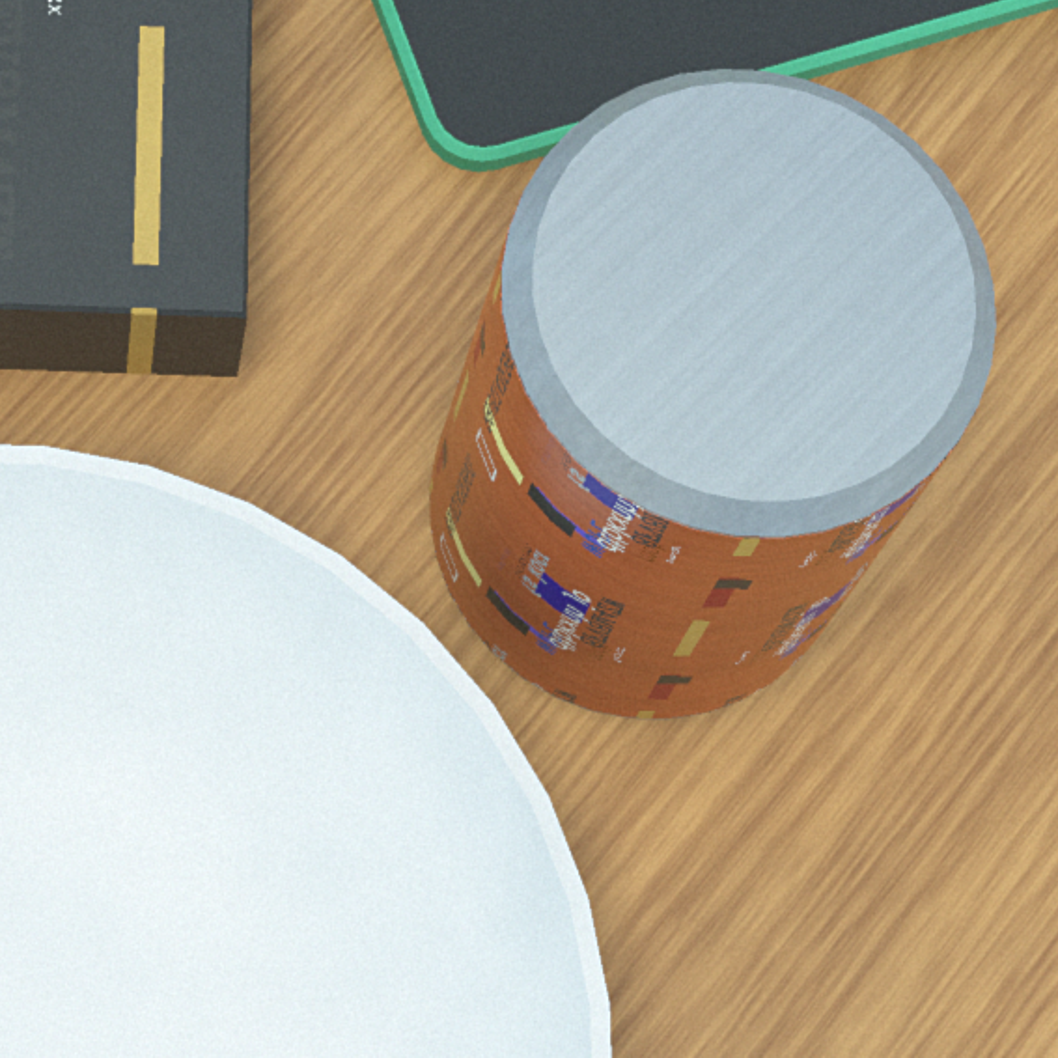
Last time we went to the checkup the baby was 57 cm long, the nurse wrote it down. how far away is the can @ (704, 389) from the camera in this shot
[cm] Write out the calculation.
Physical span ≈ 7.2 cm
Edges: (477, 321), (934, 474)
Span in the image = √((934 - 477)² + (474 - 321)²) = 482 px
Focal length ≈ 3800 px
Depth = focal length · physical span / span in the image = 3800 · 7.2 / 482 = 56.8 cm
